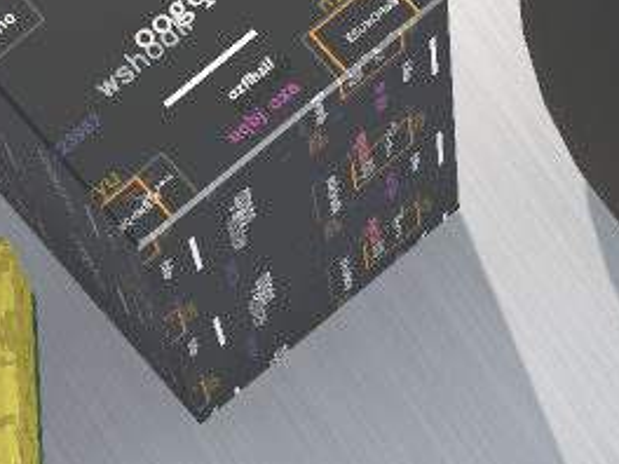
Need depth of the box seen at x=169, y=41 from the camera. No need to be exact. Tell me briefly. 24 inches from the camera.
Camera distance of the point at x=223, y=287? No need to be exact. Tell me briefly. Somewhere near 26 inches.
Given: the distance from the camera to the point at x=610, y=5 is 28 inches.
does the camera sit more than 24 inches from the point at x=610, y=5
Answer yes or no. yes
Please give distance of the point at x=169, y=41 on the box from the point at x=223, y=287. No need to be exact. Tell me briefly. 2 inches
